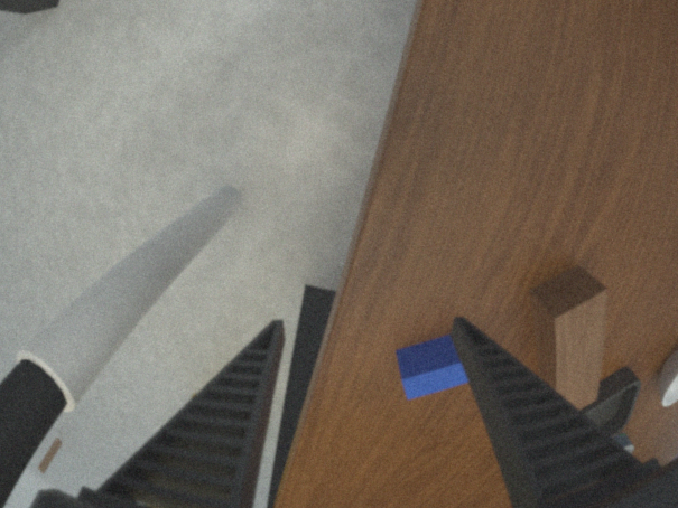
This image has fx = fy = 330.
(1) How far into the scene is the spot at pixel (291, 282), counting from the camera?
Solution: Along the camera's viewing axis, the spot at pixel (291, 282) is 1025 mm out.
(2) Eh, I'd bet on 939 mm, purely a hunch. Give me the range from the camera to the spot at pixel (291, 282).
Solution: Relative to the camera, the spot at pixel (291, 282) sits at a depth of 1025 mm.
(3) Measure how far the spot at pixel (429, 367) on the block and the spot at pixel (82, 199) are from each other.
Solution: A string stretched from the spot at pixel (429, 367) on the block to the spot at pixel (82, 199) would measure 1220 mm.
